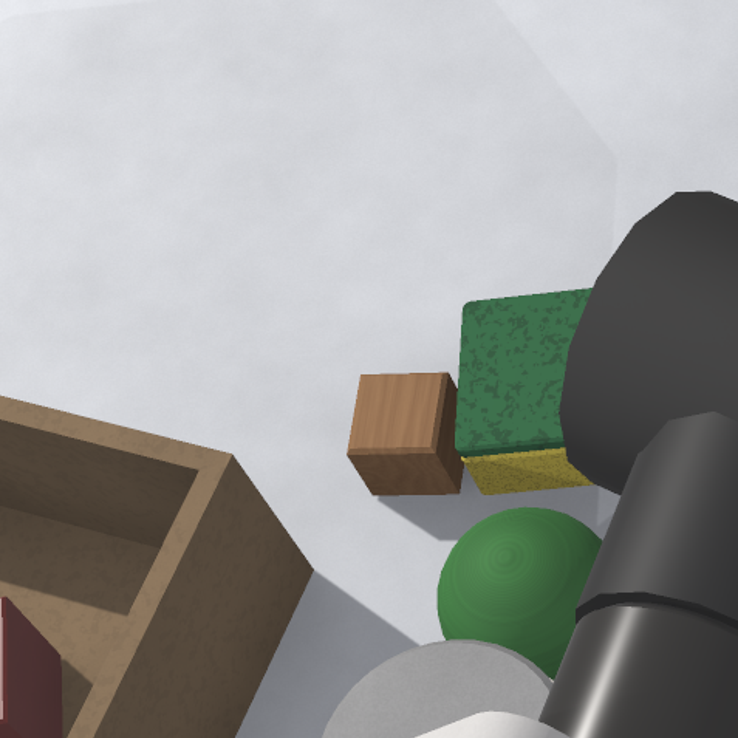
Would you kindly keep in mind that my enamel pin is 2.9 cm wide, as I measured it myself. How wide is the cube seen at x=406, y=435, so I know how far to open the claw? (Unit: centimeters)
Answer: 3.3
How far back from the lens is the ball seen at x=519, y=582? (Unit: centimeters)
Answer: 85.8
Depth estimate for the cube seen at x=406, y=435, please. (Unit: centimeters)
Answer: 92
